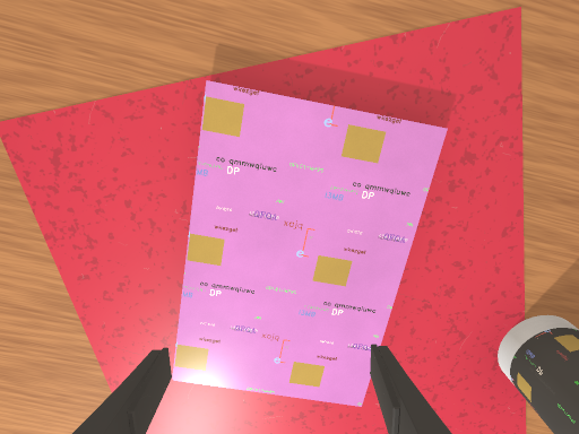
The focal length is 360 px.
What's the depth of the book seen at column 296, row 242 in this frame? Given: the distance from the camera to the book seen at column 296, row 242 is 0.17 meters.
0.17 meters

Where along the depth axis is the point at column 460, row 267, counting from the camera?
about 0.186 meters

